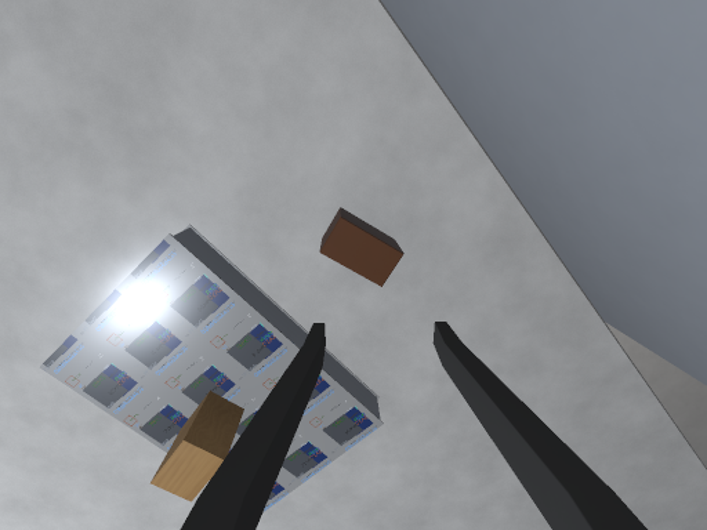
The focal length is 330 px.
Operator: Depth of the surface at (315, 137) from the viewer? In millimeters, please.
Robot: 255mm
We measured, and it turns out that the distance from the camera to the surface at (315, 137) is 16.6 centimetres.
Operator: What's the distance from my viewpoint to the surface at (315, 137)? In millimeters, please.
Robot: 166mm
